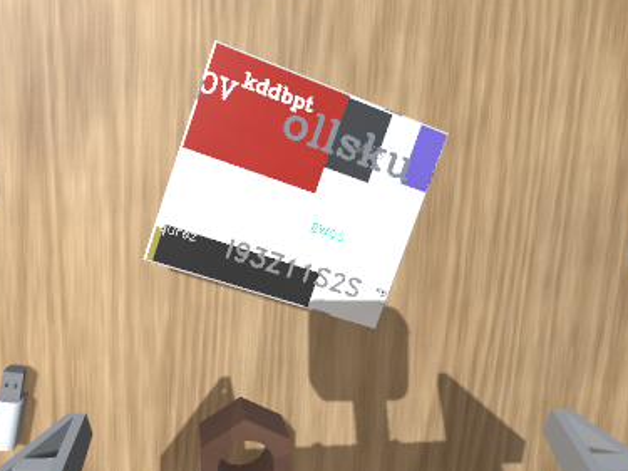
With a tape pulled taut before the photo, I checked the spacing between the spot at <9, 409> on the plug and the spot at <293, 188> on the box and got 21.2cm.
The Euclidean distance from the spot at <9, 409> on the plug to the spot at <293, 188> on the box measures 21.2cm.
